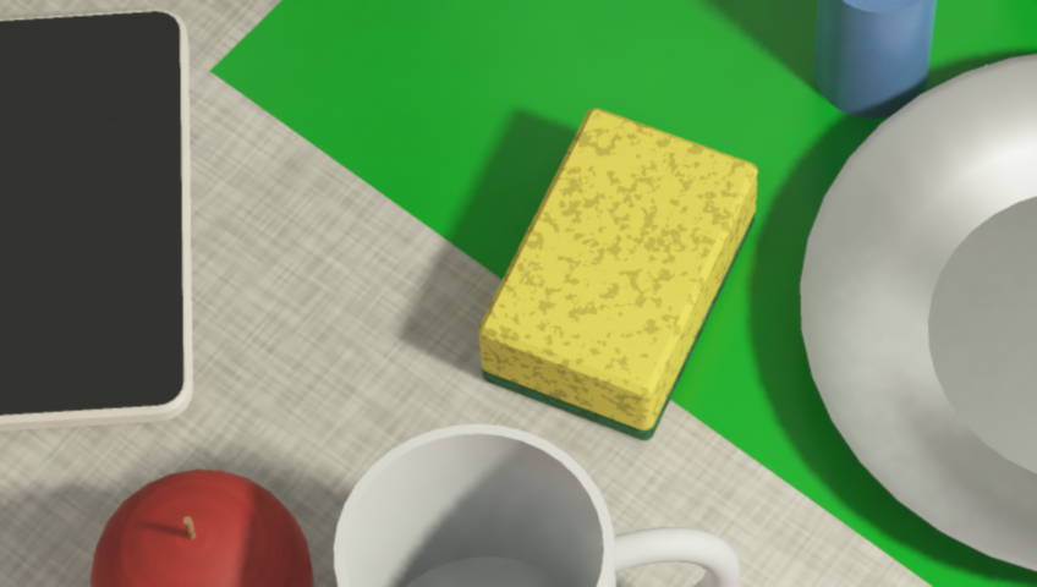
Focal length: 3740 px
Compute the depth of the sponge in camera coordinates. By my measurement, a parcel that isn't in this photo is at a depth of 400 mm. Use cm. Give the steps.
True size ≈ 9.3 cm
Endpoints: (554, 406), (680, 139)
Size in the image = √((680 − 554)² + (406 − 139)²) = 295 px
Depth = focal length × true size / size in the image = 3740 × 9.3 / 295 = 117.9 cm
